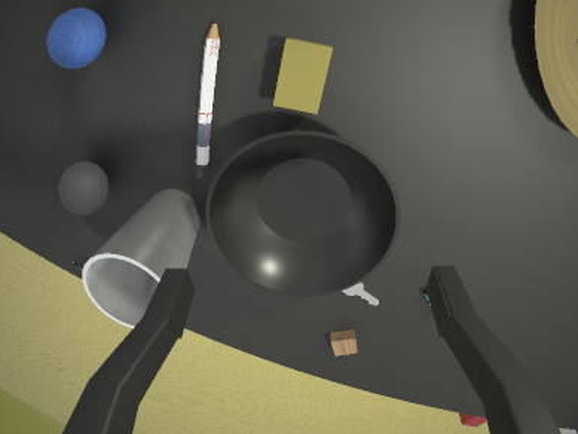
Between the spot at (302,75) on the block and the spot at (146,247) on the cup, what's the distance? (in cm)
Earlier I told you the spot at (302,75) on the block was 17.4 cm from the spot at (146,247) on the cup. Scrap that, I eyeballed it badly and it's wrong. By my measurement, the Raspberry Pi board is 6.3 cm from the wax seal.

around 13.8 cm

